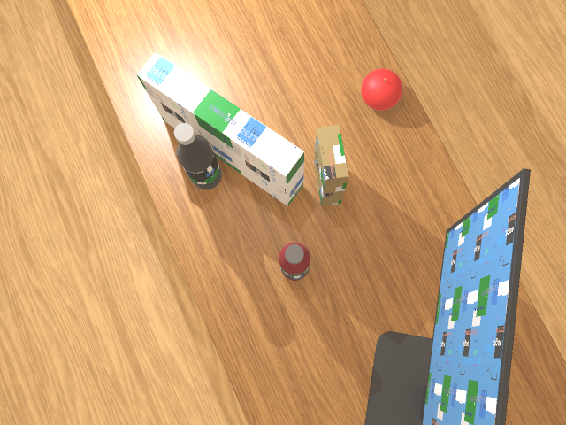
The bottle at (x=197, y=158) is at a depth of 38.4 inches.
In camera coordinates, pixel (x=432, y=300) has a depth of 42.2 inches.
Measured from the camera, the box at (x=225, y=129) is 37.1 inches away.
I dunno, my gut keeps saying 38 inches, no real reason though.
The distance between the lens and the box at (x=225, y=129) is 37.1 inches.
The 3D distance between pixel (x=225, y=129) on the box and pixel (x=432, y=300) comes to 18.9 inches.
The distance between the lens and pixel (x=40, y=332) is 69.8 inches.
